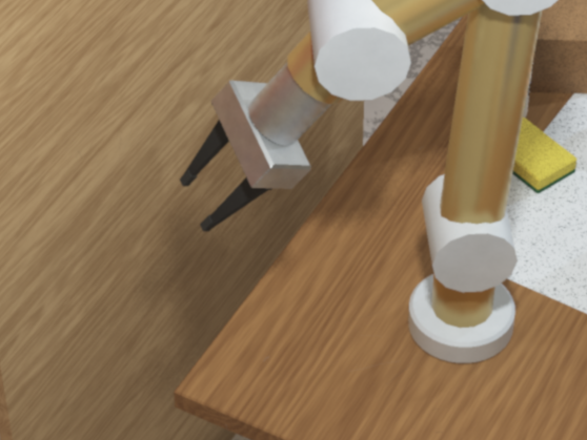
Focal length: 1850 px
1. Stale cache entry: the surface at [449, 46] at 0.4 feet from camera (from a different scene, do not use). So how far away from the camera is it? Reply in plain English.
It's about 8.2 feet away.
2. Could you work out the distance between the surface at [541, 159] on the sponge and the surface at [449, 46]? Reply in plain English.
It's about 0.9 feet.
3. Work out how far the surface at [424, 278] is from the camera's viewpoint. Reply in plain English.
About 7.2 feet.
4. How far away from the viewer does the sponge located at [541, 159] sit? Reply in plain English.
The camera is 7.5 feet from the sponge located at [541, 159].
